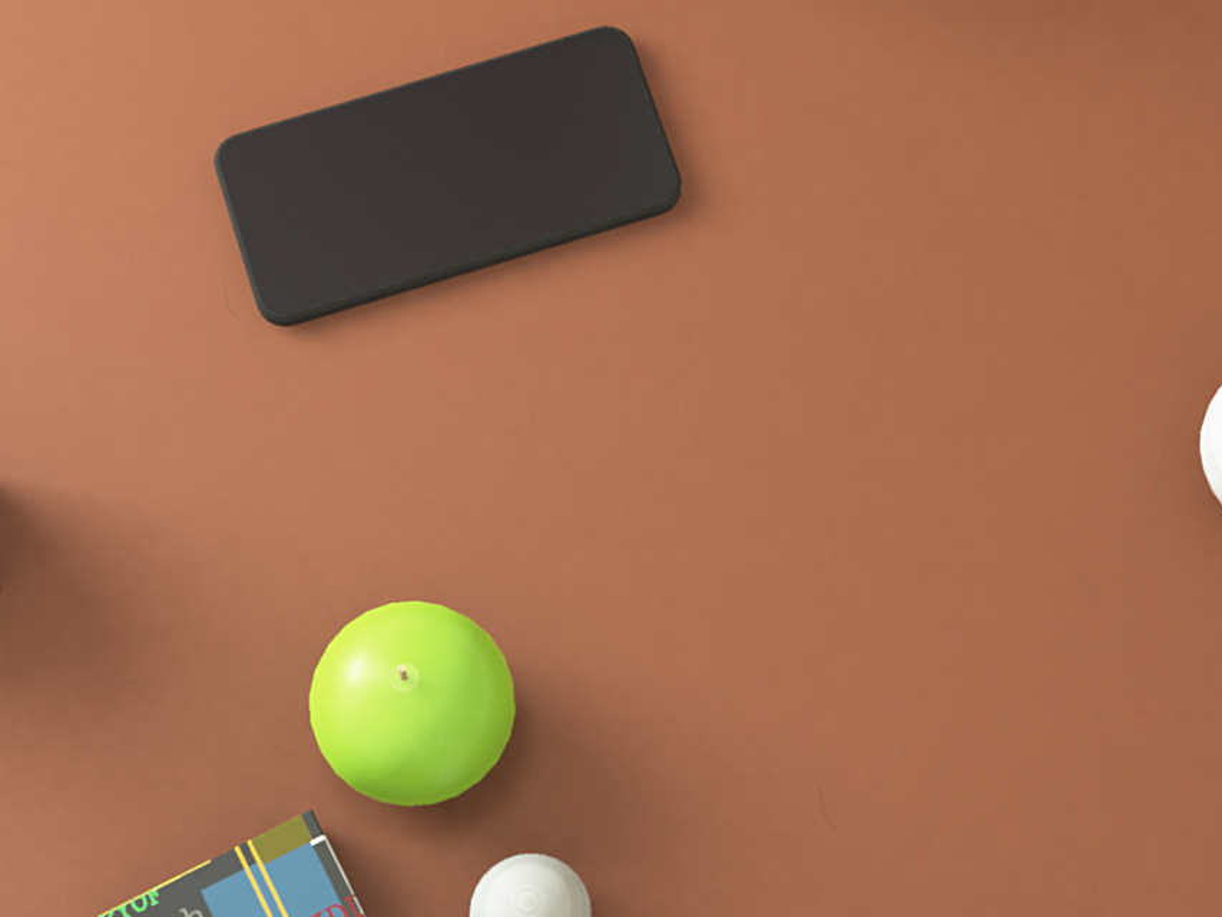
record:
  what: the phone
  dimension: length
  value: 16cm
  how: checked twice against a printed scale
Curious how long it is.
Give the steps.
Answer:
Real span: about 16.0 cm (as stated)
No estimate is needed, so the answer is 16.0 cm.
